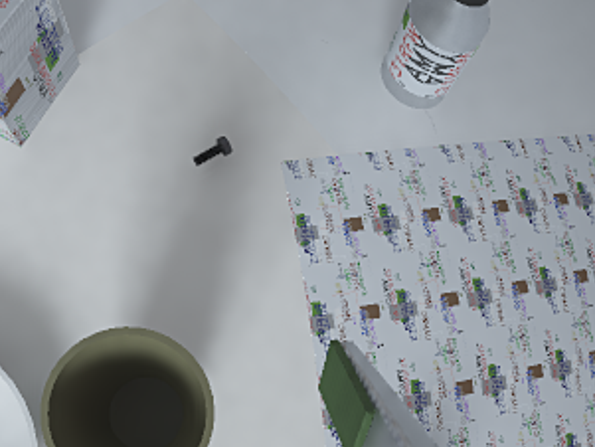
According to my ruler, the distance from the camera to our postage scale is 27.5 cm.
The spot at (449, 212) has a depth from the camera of 36.3 cm.
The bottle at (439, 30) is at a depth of 31.2 cm.
